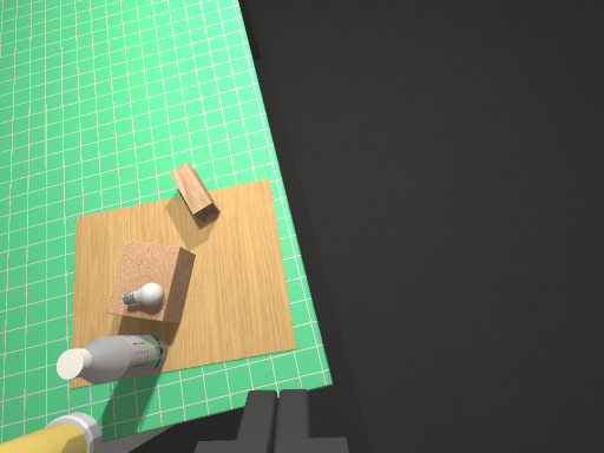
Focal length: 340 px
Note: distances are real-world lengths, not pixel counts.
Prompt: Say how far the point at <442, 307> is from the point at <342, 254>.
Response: The distance is about 16.5 inches.

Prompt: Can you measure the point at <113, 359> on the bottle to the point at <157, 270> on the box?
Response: The distance is about 5.1 inches.

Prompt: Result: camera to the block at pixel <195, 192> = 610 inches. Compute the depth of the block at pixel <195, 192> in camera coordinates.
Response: Roughly 21 inches. The 610 inches figure must have the wrong number or unit.

